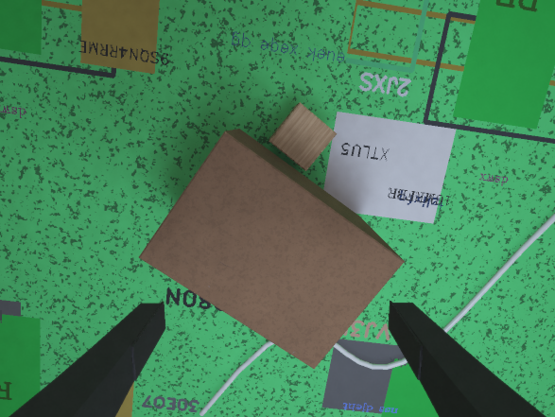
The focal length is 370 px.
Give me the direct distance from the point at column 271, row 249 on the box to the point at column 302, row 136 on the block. 8.8 cm
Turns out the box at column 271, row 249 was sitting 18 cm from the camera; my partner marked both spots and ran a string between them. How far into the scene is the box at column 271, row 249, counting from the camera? 18 cm
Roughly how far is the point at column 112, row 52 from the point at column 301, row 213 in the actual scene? 17.5 cm
